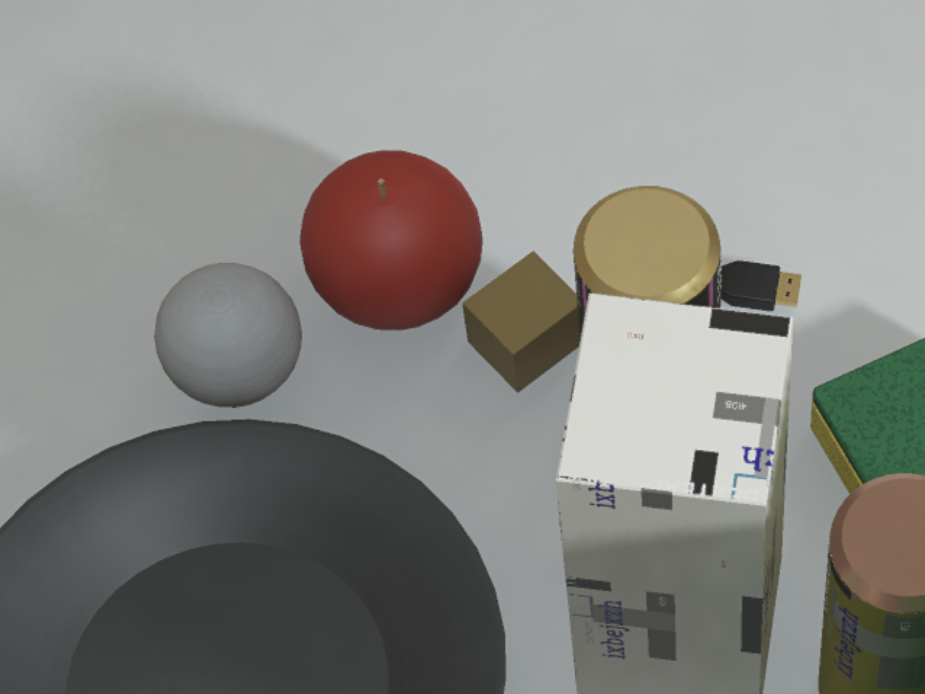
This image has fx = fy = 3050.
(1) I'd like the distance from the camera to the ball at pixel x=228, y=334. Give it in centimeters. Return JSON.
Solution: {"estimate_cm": 116.6}
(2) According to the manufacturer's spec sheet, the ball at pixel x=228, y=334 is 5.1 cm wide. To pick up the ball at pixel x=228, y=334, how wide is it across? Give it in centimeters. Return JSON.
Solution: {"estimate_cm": 5.1}
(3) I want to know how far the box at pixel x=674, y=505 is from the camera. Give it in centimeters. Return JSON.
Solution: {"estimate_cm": 91.3}
